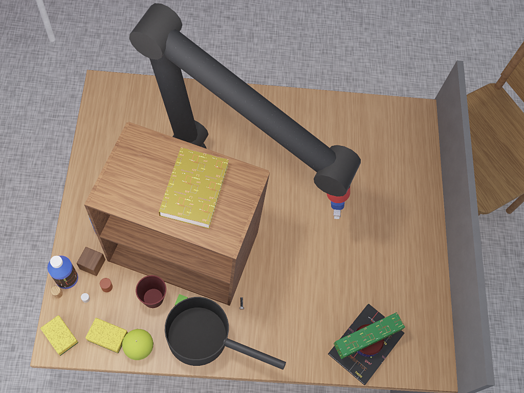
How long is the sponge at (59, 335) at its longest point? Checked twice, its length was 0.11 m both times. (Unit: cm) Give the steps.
True size: about 11.0 cm (your figure)
There's nothing to calculate: the length is 11.0 cm.
